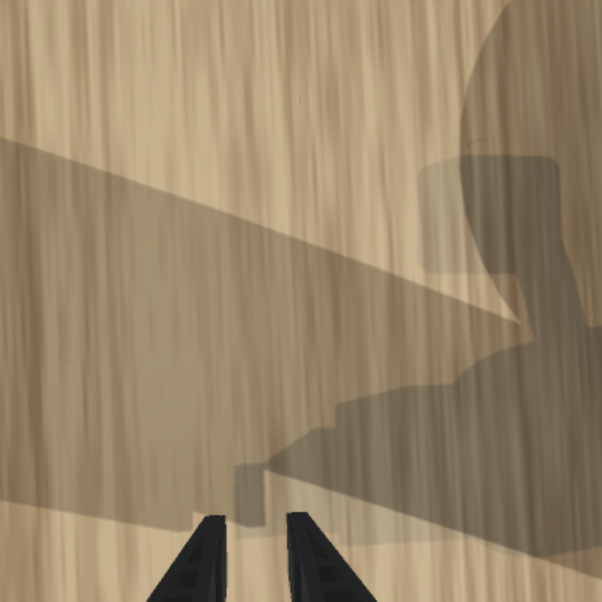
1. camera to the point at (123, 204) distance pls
14.1 cm
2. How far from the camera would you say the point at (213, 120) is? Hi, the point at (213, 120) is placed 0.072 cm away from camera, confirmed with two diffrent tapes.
I think there's been a mix-up: it looks like 14.4 cm, not 0.072 cm.
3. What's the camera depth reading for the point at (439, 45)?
15.3 cm
